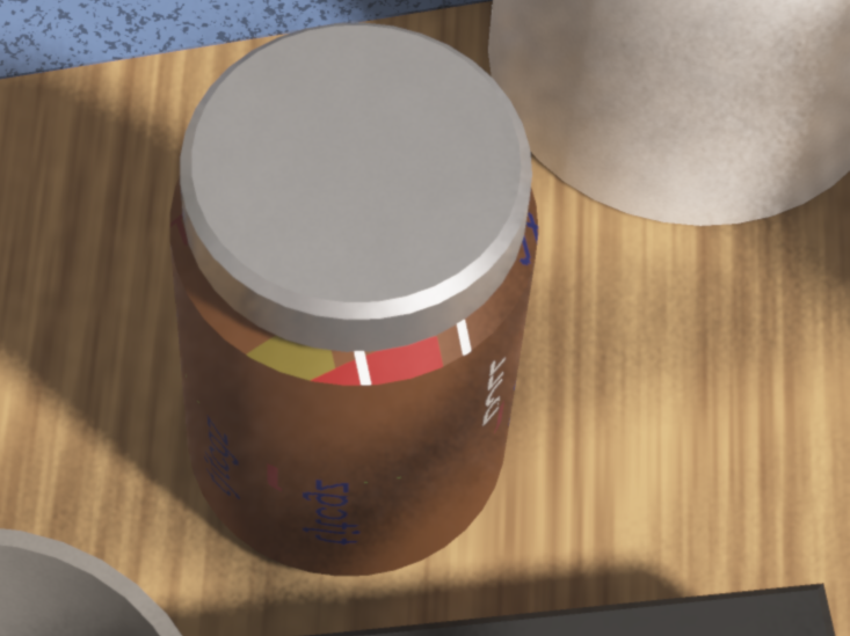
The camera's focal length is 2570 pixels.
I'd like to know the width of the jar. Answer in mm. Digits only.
62
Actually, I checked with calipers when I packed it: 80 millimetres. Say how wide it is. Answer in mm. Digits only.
80
